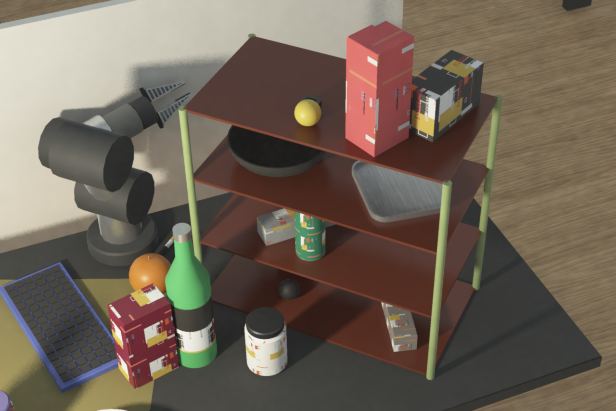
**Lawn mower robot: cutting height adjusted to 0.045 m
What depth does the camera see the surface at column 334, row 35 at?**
Its depth is about 2.43 m.

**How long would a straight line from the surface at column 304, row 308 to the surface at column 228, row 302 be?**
That's roughly 0.15 m.

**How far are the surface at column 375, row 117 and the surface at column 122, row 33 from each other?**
Around 0.75 m, point to point.

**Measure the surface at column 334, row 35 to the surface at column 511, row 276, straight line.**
My estimate is 0.67 m.

